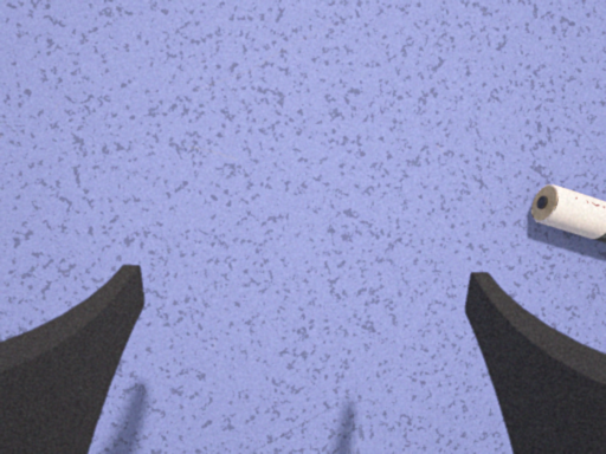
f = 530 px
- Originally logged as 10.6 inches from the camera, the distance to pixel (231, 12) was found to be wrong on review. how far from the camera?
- 6.8 inches
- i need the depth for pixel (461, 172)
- 7.6 inches
